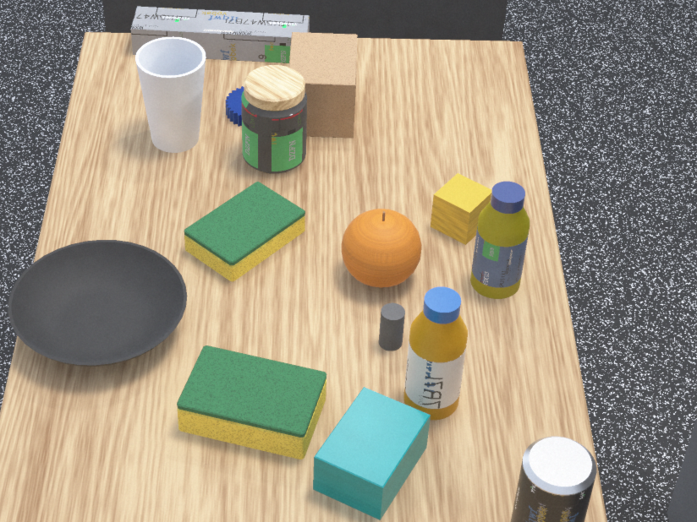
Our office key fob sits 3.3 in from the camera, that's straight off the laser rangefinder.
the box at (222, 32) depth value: 61.7 in
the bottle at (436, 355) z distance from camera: 45.7 in
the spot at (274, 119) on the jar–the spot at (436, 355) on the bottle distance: 13.8 in
